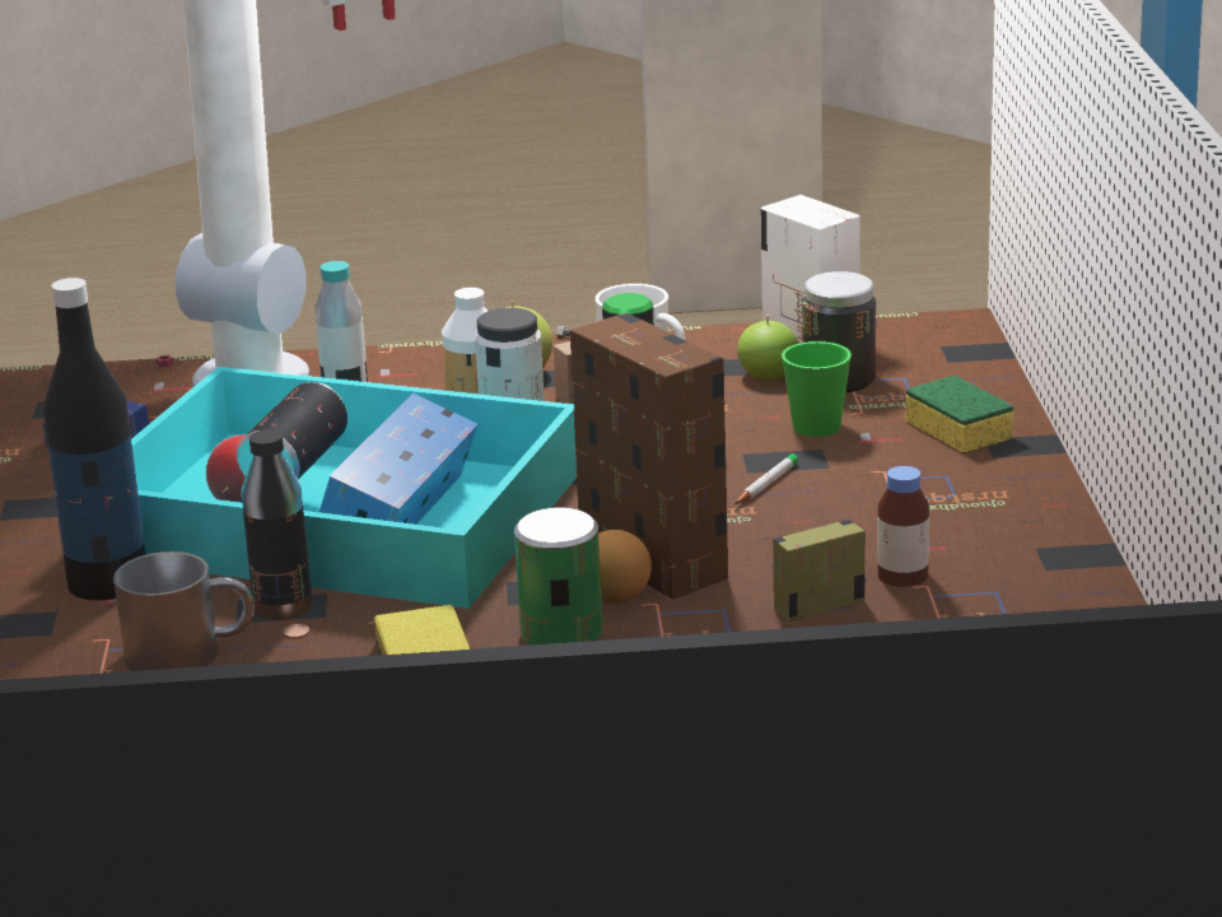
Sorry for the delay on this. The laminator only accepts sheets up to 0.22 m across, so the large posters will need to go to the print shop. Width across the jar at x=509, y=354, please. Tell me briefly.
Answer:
The width of the jar at x=509, y=354 is 0.07 m.
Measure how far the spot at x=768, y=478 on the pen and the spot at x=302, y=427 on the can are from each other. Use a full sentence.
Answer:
Between the spot at x=768, y=478 on the pen and the spot at x=302, y=427 on the can, the distance is 0.46 m.
